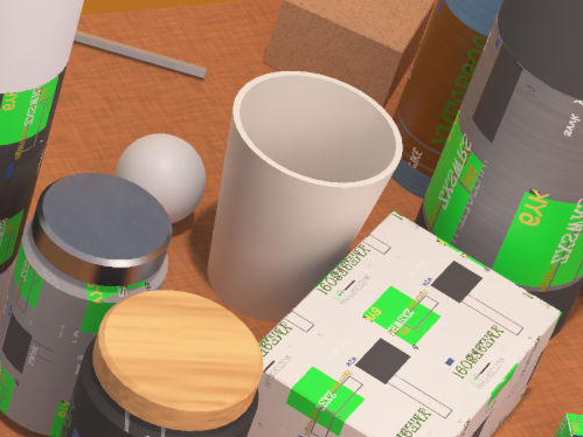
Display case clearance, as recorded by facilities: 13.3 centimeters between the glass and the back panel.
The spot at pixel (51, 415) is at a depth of 105.7 centimeters.
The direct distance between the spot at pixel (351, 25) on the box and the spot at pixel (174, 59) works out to 9.3 centimeters.
